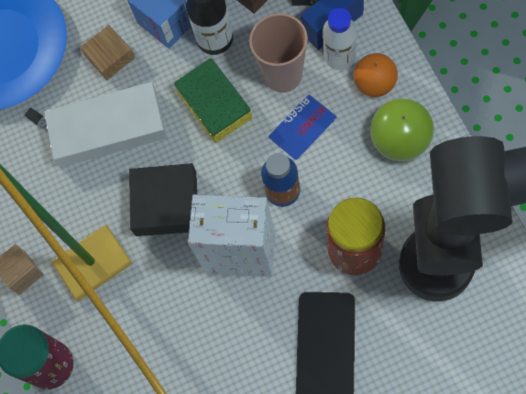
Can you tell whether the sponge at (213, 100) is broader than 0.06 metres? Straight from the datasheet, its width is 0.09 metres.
yes
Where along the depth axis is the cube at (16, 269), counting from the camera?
~1.77 metres
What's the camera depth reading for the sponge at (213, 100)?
~1.83 metres
